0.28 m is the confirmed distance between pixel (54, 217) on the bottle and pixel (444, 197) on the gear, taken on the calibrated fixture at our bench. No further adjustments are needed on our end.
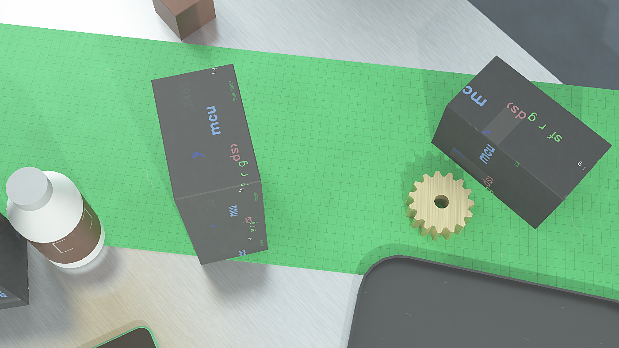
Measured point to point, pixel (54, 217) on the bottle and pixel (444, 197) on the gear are 0.28 m apart.
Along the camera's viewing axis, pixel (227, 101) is 0.46 m out.
